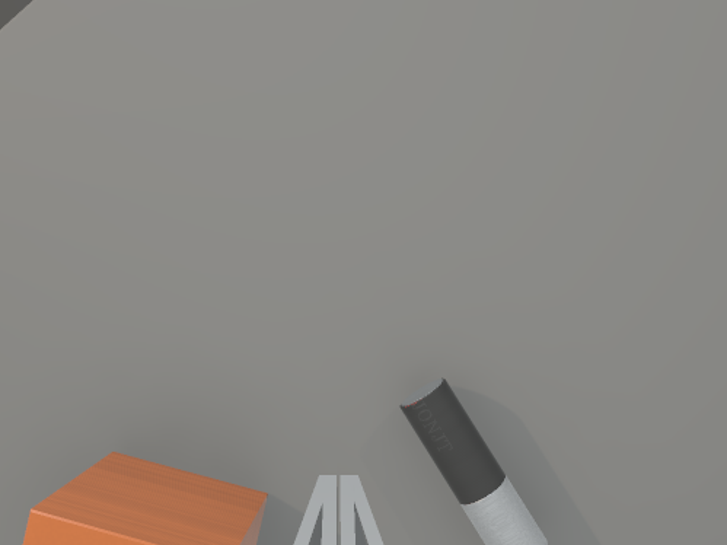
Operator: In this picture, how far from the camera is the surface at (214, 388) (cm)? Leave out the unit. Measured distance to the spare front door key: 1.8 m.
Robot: 20.3
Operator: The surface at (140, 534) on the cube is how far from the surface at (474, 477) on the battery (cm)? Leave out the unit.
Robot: 8.2
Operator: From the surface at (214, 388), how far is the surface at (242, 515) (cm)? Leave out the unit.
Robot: 3.6
